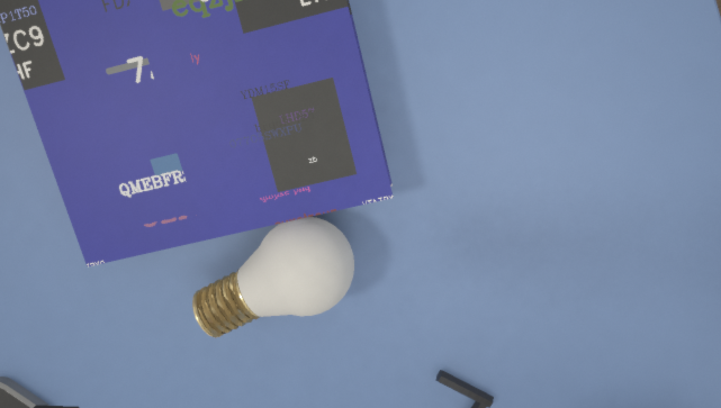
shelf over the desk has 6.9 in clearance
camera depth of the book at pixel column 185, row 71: 9 in
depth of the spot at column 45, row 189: 10.8 in
